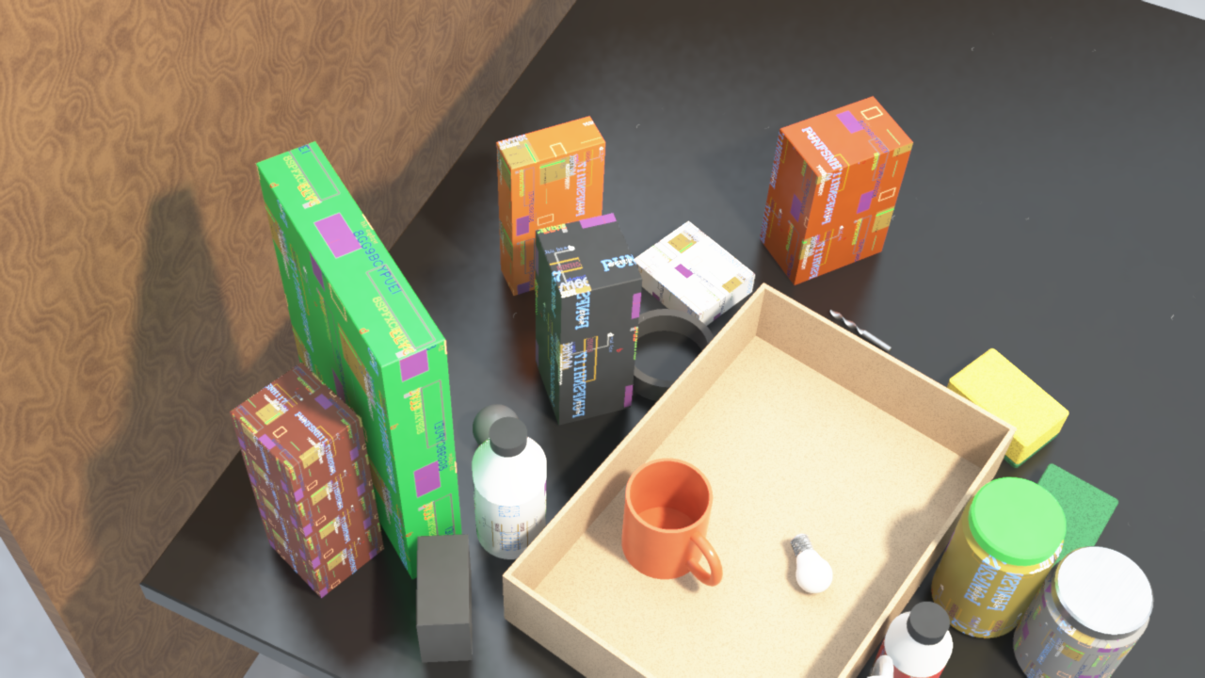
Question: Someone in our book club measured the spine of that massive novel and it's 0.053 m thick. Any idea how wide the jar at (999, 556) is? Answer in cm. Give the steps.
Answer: Distance from the camera ≈ 113.2 cm
Edges: (952, 535), (1043, 580)
Span in the image = √((1043 − 952)² + (580 − 535)²) = 102 px
Focal length ≈ 1450 px
Real span = distance from the camera × span in the image ÷ focal length = 113.2 × 102 ÷ 1450 = 8.0 cm
